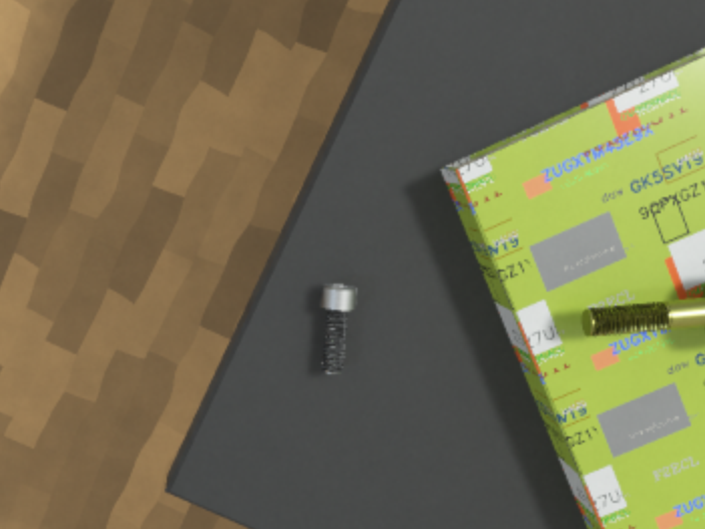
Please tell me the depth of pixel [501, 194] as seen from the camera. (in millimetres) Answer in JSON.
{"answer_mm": 418}
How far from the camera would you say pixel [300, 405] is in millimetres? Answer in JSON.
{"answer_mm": 446}
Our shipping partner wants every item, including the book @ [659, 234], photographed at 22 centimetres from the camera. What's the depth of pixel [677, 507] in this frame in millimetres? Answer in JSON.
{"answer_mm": 444}
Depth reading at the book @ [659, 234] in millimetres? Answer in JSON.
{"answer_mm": 428}
